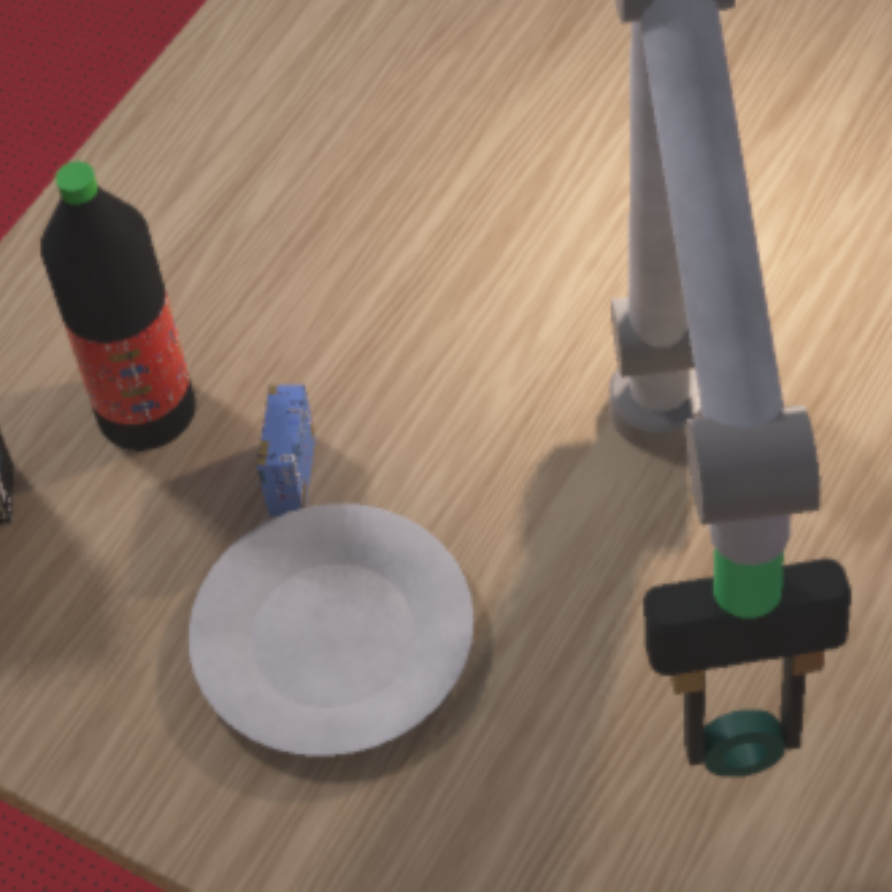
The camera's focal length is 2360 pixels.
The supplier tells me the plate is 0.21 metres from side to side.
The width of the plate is 0.21 metres.
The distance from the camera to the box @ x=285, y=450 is 1.78 metres.
